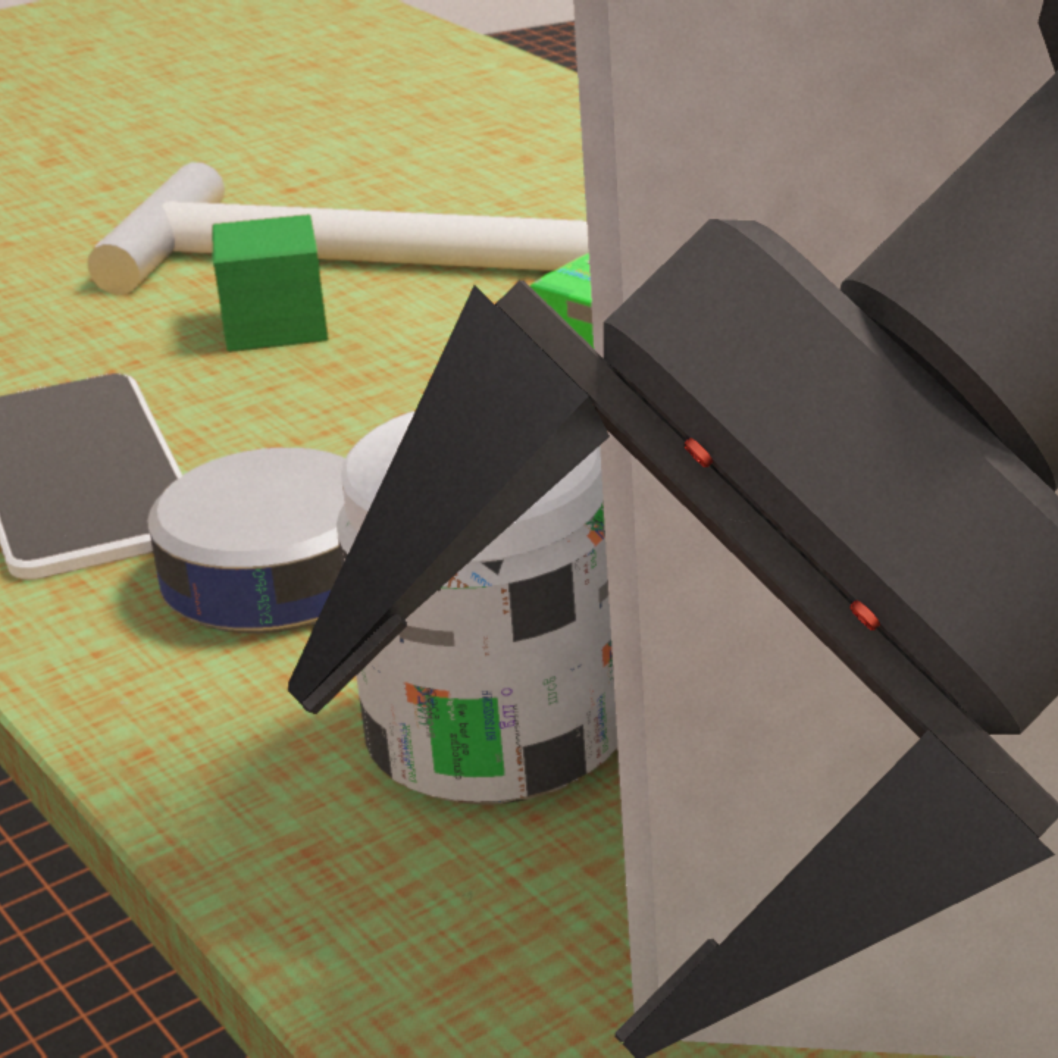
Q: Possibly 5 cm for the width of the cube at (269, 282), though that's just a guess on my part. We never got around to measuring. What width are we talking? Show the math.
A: Distance ≈ 94.4 cm
Opposite edges: (218, 289), (320, 275)
Apparent span = √((320 - 218)² + (289 - 275)²) = 103 px
Focal length ≈ 2080 px
Actual span = distance · apparent span / focal length = 94.4 · 103 / 2080 = 4.7 cm
